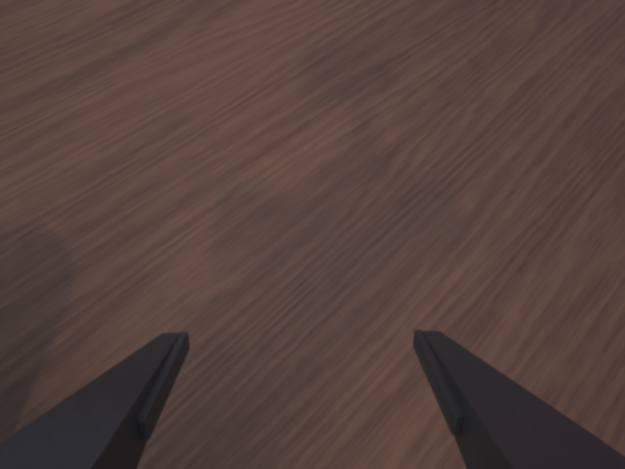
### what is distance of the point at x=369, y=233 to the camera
23.9cm

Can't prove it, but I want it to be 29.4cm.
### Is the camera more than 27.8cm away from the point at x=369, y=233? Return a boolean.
false

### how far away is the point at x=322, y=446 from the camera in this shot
18.7cm

